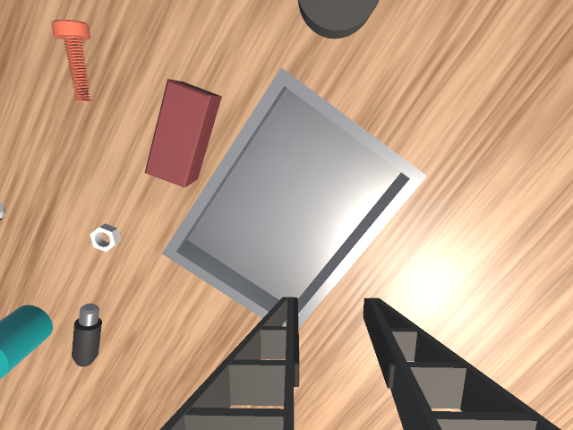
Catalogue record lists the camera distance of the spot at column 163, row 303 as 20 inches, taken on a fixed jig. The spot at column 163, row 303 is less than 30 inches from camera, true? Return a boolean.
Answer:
True
